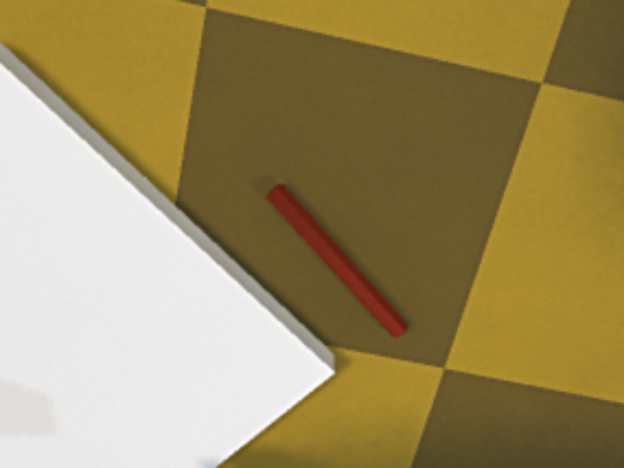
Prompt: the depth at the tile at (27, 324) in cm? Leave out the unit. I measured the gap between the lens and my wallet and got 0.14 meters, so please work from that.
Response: 12.2

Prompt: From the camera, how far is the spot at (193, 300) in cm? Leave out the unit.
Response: 12

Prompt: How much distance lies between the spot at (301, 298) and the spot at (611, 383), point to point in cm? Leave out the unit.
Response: 5.7

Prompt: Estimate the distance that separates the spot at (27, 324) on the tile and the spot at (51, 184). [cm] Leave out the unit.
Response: 2.5

